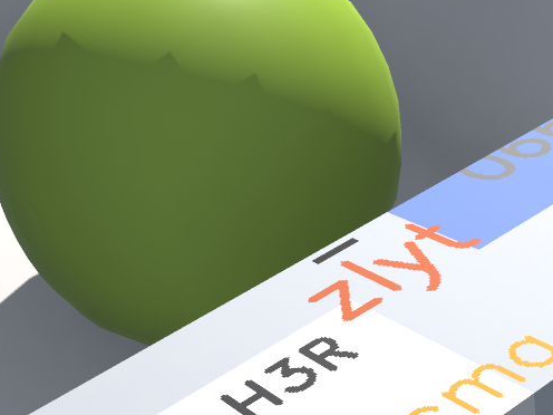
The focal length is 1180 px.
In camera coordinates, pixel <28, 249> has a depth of 8.7 in.
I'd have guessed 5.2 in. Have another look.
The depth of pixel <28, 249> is 8.7 in.
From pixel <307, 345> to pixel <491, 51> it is 5.6 in.
